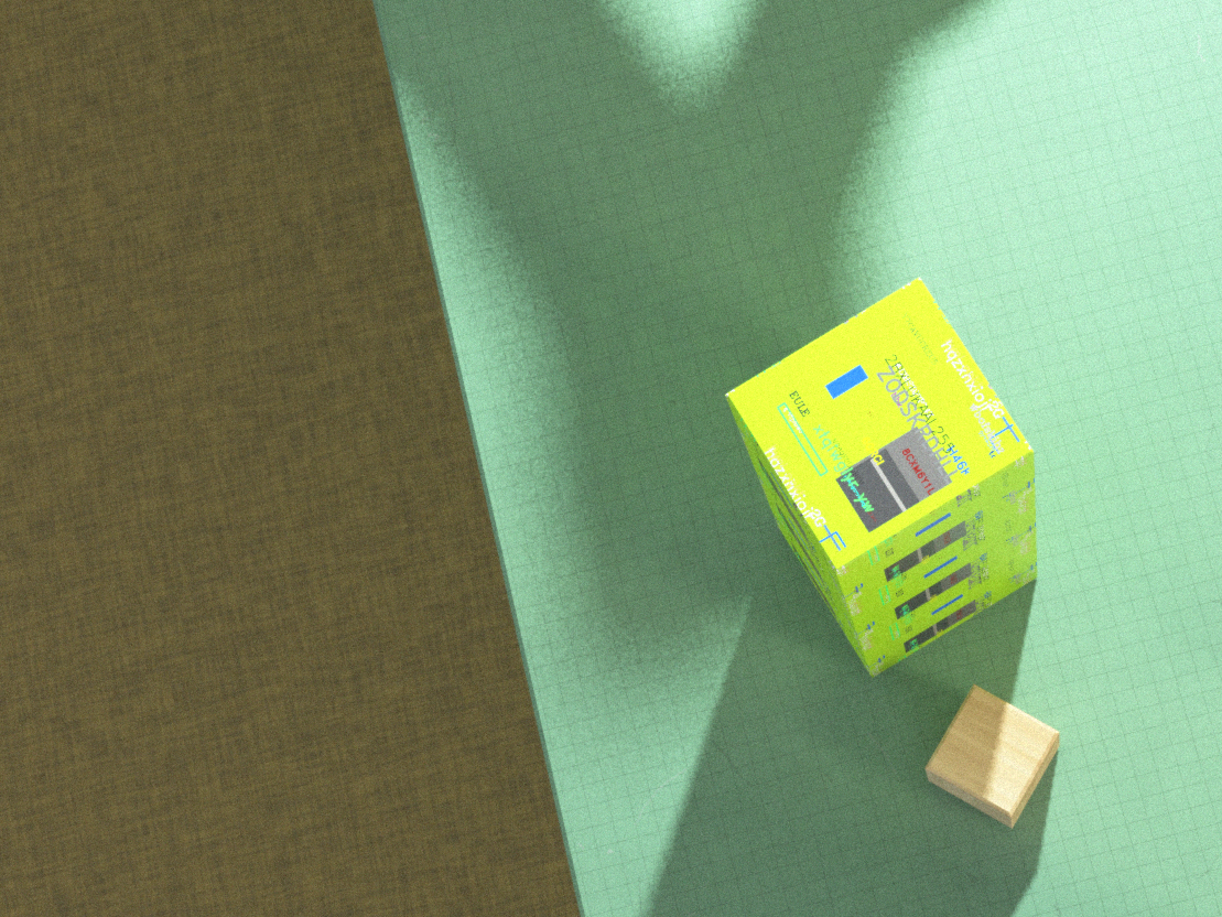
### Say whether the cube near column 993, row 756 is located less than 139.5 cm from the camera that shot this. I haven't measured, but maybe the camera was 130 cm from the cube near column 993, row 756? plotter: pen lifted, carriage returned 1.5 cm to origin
Yes

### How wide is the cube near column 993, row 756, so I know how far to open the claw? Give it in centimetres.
3.8

